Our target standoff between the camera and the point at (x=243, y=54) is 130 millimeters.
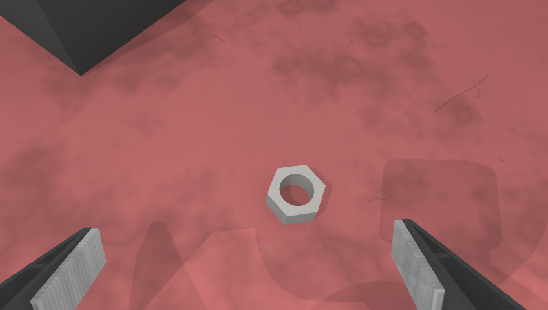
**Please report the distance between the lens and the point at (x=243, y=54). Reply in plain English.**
It's about 176 millimeters away.

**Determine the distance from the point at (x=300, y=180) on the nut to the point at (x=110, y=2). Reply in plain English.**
They're about 109 millimeters apart.

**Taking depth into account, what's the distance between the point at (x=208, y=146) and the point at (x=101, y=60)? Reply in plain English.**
~67 millimeters

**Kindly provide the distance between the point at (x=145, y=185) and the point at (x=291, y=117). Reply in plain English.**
67 millimeters or so.

